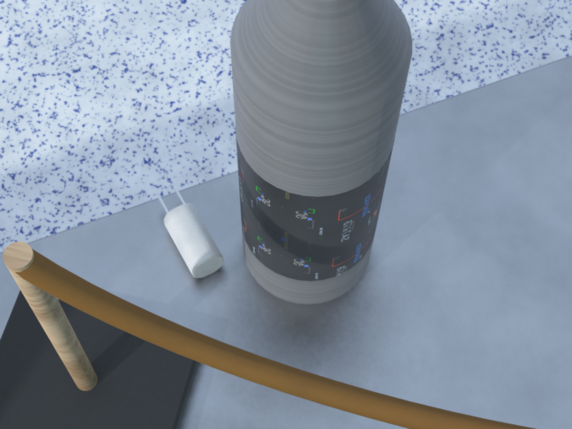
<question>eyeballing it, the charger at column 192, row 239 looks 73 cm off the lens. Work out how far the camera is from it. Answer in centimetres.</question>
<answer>Roughly 66.8 cm.</answer>
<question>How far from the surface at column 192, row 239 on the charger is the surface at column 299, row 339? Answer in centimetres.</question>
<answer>Roughly 9.6 cm.</answer>
